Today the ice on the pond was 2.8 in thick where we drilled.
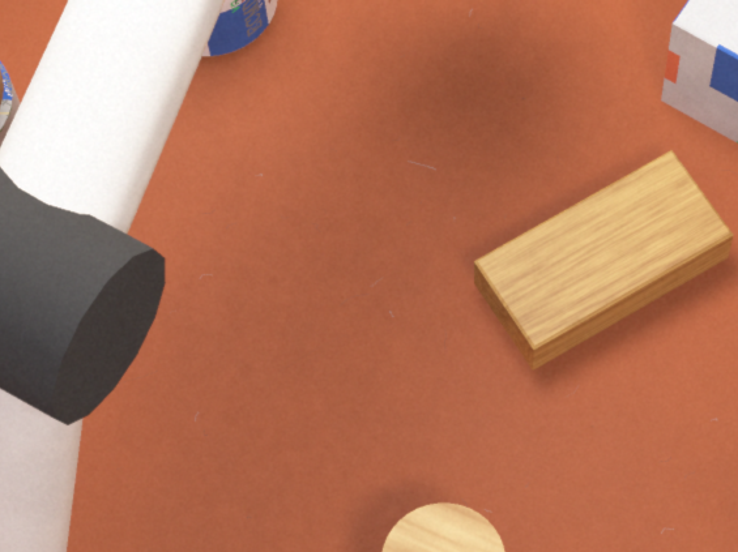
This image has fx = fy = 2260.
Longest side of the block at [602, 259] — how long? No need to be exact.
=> I'd put the block at [602, 259] at 5 in.
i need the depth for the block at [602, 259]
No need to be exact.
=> Roughly 45 in from the viewpoint.
